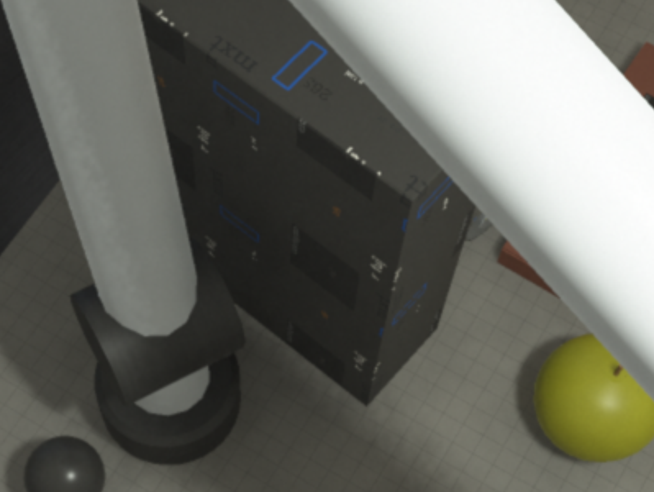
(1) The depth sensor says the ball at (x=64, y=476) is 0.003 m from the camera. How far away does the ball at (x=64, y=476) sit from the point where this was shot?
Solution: It looks closer to 0.579 m, so I'd double-check that 0.003 m.
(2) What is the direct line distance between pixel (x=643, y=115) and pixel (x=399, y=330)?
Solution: 0.322 m
